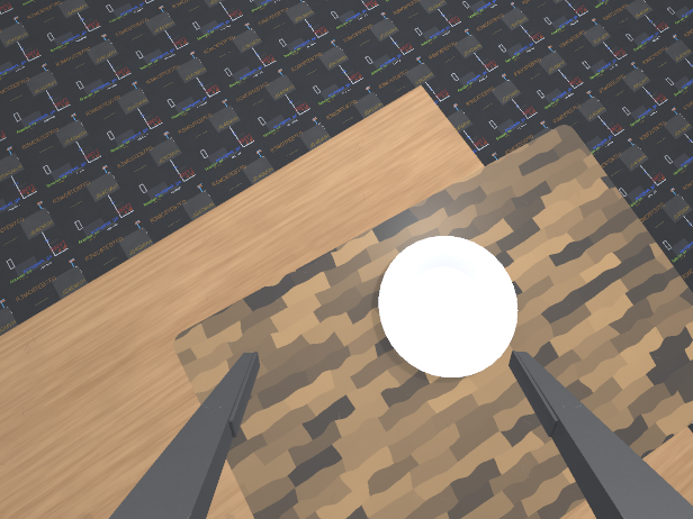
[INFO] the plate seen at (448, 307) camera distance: 402 millimetres
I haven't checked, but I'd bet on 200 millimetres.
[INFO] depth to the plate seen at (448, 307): 402 millimetres
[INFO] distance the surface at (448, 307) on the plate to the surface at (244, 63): 1300 millimetres
